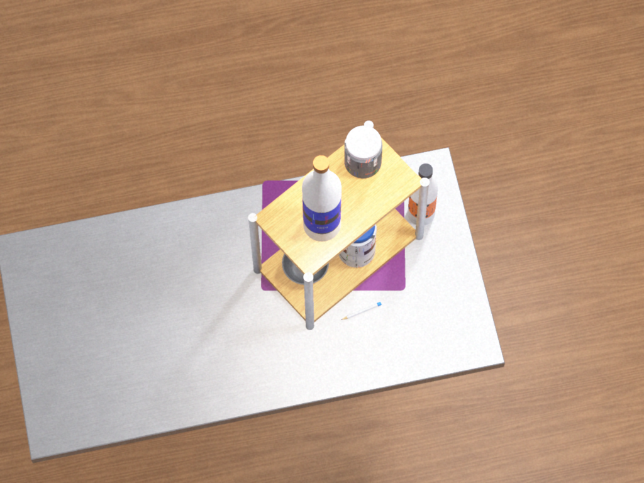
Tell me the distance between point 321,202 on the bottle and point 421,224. 0.47 m
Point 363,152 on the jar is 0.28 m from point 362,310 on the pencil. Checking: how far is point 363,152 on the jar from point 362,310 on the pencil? 0.28 m
